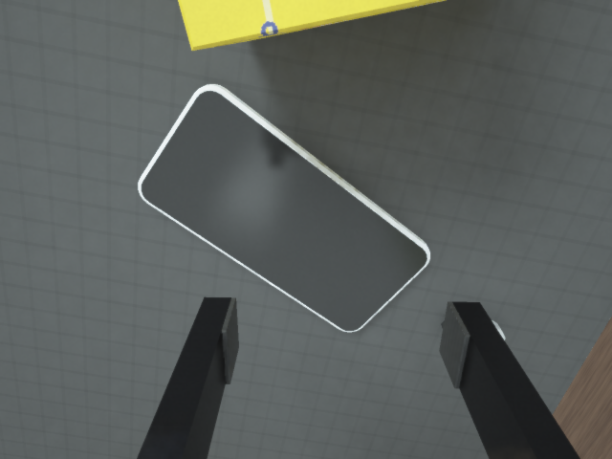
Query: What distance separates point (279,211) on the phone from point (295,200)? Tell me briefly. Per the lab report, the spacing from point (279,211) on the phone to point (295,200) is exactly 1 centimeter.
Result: Straight line: 1 centimeter.
